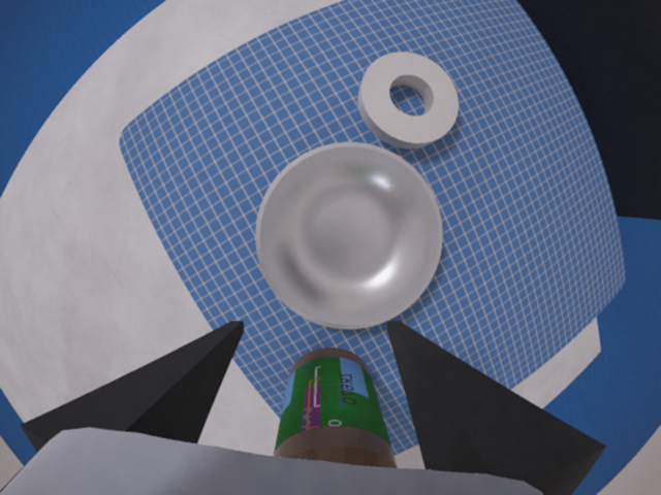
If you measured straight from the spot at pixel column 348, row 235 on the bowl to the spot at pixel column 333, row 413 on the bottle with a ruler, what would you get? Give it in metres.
approx. 0.115 m
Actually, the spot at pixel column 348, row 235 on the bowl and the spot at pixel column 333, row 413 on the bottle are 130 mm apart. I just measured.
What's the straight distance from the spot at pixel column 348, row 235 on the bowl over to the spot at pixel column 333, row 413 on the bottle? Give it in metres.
0.13 m
